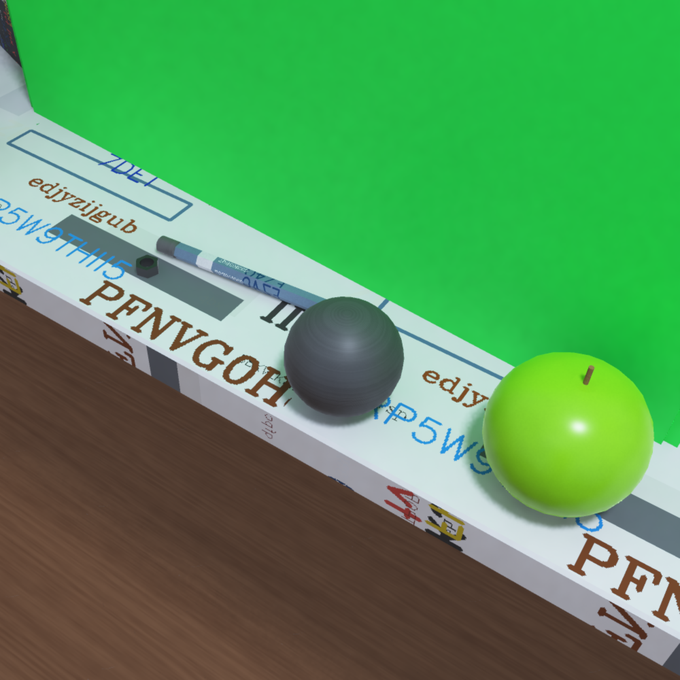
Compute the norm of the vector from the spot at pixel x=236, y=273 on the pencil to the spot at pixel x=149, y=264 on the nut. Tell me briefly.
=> Close to 2.2 in.
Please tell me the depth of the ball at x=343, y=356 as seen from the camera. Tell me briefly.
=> I'd say 15.7 in.
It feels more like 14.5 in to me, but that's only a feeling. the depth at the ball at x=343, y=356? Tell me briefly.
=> Around 15.7 in.
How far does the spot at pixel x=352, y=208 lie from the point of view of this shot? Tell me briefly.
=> Roughly 18.9 in.
